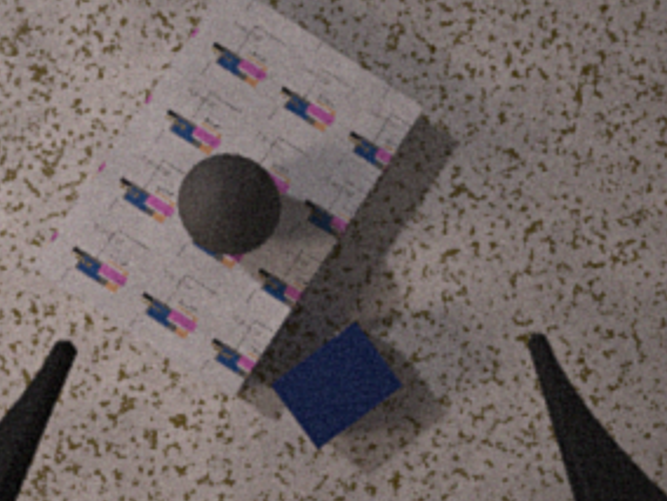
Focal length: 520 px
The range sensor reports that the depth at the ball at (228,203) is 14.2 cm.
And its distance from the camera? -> 14.2 cm
